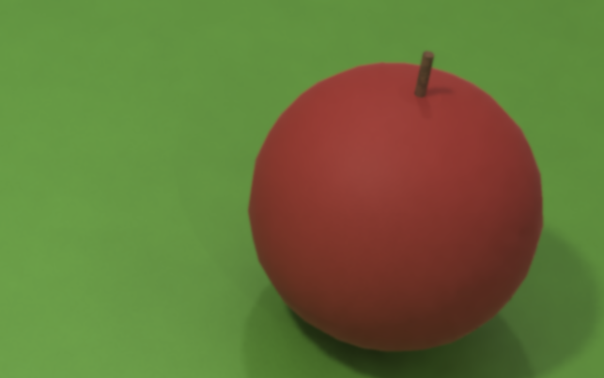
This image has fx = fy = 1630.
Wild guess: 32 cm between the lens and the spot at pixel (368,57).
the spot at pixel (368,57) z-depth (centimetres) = 47.4
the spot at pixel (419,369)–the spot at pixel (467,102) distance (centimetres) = 6.3
